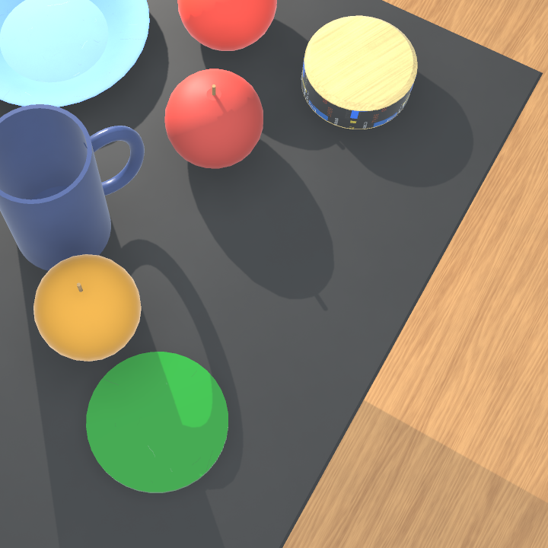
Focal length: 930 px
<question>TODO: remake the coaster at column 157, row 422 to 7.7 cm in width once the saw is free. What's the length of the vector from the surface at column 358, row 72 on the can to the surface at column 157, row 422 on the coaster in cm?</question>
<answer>approx. 29.7 centimetres</answer>
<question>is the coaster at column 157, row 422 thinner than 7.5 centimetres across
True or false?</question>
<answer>false</answer>
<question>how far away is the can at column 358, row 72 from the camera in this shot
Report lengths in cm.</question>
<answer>approx. 69.2 centimetres</answer>
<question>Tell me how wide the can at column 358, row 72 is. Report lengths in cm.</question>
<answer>approx. 8.3 centimetres</answer>
